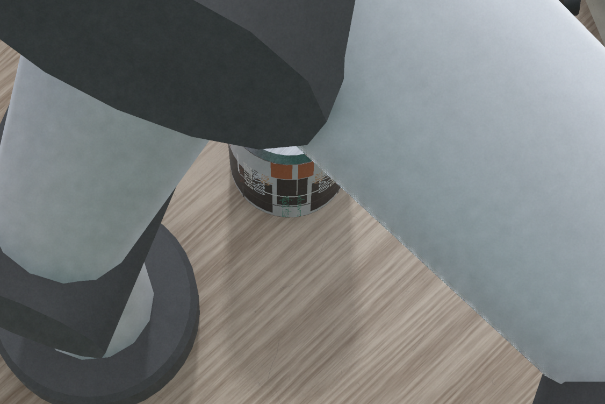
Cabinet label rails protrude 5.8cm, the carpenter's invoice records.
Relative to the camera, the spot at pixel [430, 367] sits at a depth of 98cm.
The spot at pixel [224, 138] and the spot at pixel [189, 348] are 56.5cm apart.
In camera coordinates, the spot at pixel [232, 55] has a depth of 35.7cm.
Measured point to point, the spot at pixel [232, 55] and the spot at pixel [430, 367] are 64.4cm apart.
